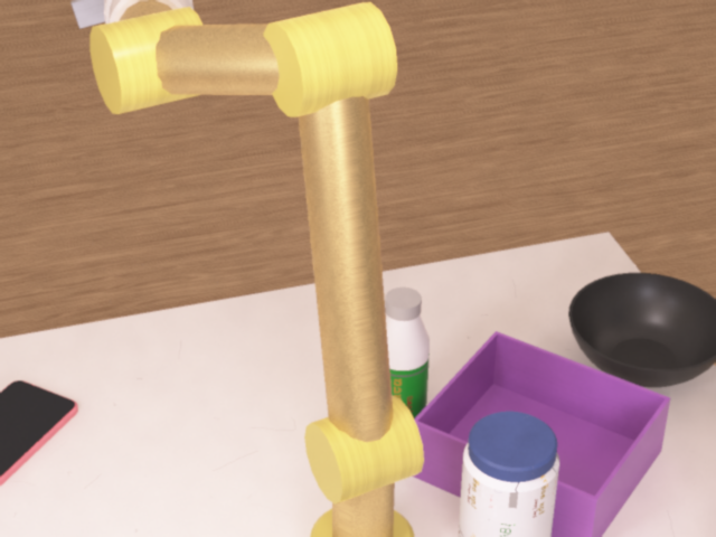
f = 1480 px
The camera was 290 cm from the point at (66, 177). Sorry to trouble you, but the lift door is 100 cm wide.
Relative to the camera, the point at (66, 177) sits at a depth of 290 cm.
